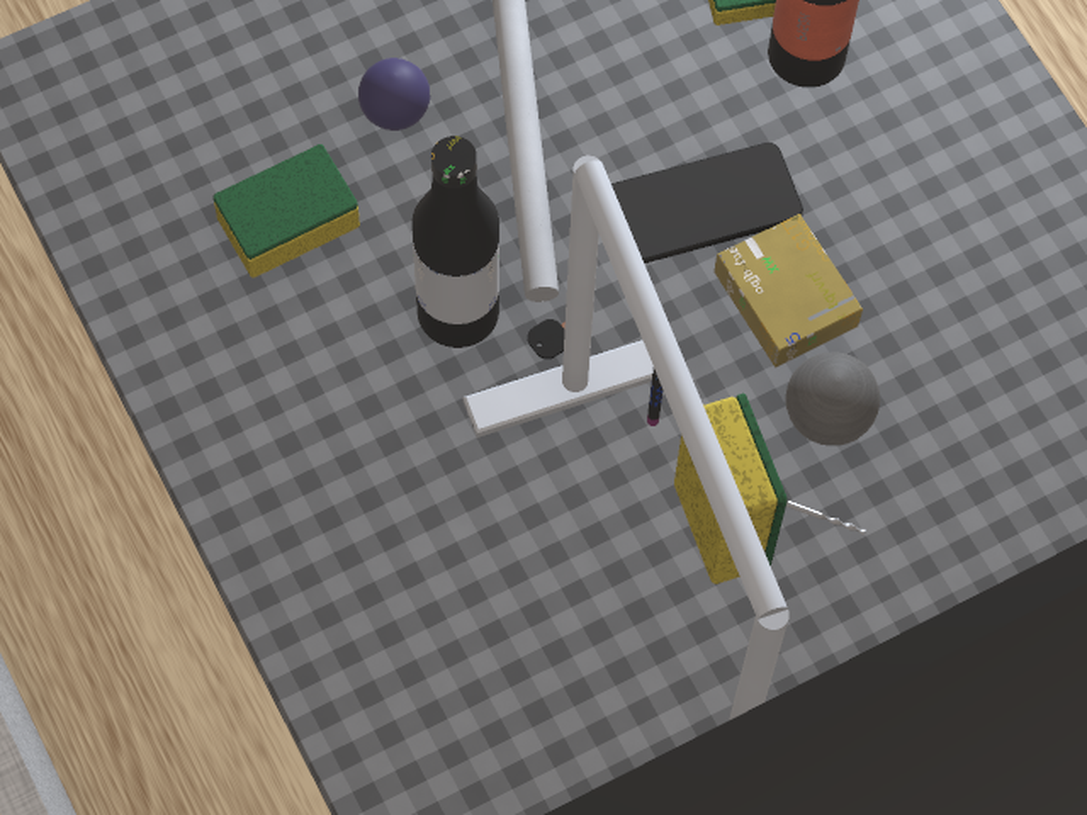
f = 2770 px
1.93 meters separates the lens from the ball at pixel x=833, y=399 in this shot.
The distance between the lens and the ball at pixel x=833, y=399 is 1.93 meters.
